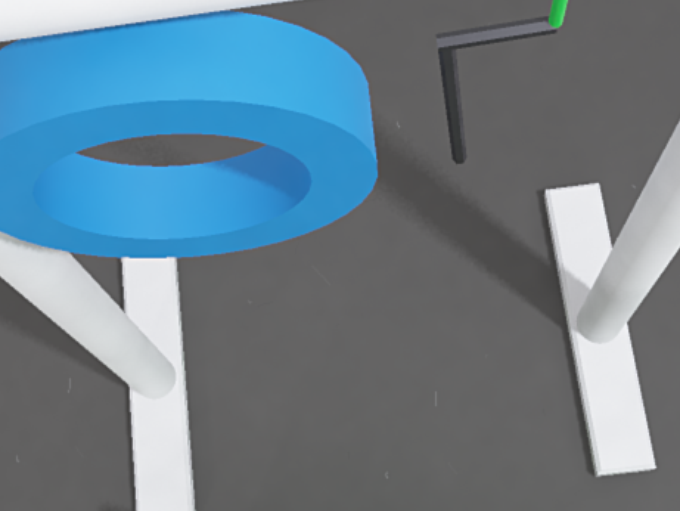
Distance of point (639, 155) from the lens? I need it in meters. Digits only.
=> 0.66
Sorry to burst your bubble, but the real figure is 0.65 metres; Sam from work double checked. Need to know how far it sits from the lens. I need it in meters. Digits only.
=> 0.65
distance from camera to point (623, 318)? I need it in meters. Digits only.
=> 0.558
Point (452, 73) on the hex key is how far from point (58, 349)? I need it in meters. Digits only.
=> 0.39
